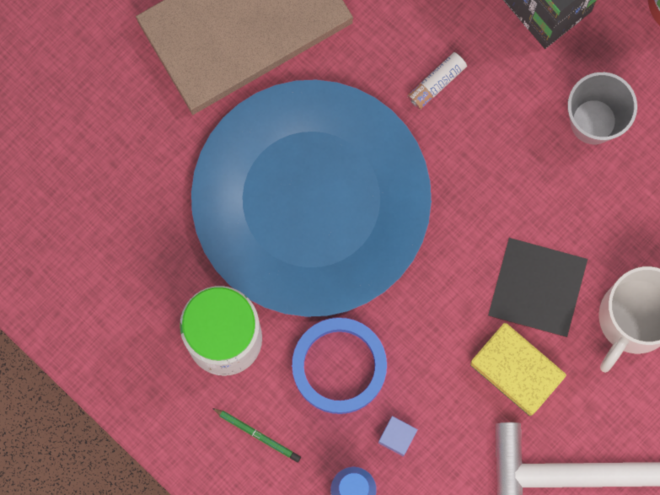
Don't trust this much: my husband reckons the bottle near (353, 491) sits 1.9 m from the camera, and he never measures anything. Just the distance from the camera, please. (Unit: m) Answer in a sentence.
Measured from the camera, the bottle near (353, 491) is 2.37 m away.

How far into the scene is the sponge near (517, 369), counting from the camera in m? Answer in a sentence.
The sponge near (517, 369) sits 2.47 m from the camera.

